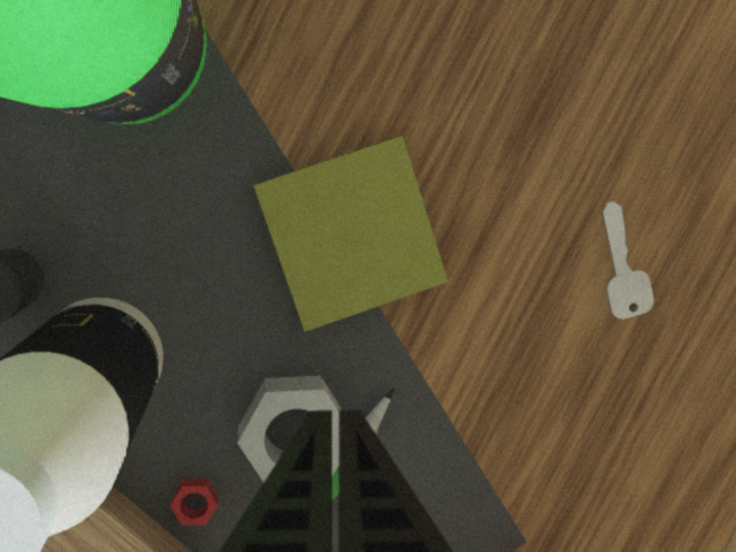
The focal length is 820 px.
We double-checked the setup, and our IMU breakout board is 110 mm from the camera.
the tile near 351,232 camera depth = 315 mm.
